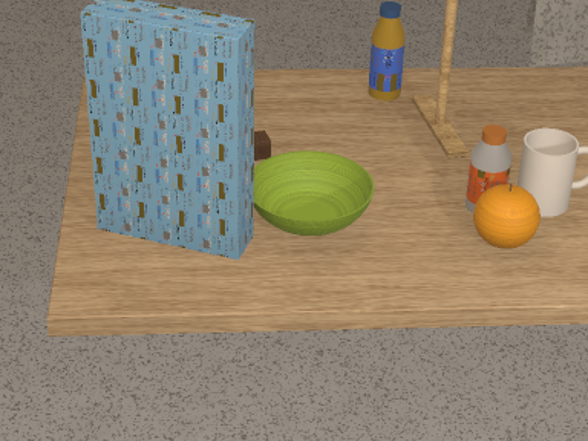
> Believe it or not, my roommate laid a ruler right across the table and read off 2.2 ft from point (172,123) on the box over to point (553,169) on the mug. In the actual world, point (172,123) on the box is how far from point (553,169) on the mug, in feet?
2.2 ft
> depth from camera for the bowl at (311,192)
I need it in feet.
7.5 ft
